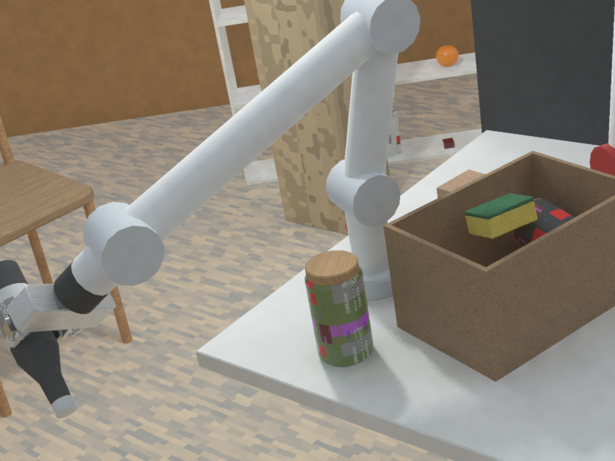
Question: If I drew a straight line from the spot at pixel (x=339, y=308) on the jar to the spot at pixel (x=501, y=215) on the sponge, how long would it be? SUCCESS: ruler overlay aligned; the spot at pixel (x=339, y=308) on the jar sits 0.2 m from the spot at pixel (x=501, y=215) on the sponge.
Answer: 0.2 m

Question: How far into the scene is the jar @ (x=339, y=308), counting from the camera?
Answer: ~1.04 m

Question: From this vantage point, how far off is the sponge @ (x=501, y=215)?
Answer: ~1.07 m

